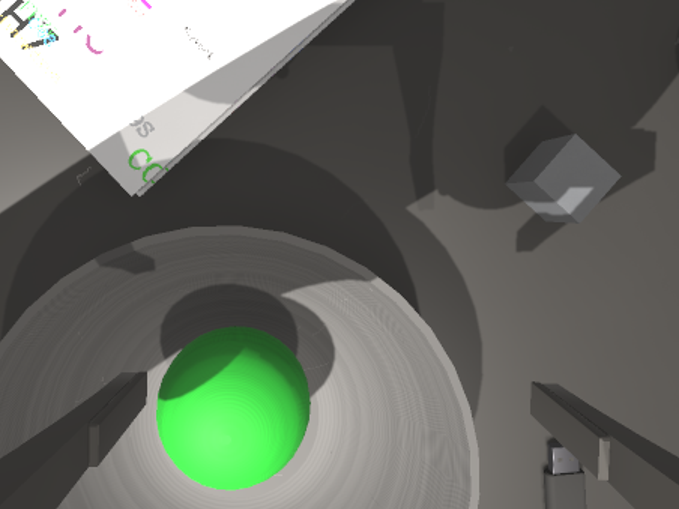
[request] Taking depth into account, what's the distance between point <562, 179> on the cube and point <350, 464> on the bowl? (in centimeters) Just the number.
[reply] 14.9
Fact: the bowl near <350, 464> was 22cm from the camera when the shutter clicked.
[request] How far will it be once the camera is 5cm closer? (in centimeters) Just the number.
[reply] 17
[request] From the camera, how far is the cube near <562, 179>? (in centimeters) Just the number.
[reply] 20.2
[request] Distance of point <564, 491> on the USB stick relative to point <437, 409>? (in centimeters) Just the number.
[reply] 9.4
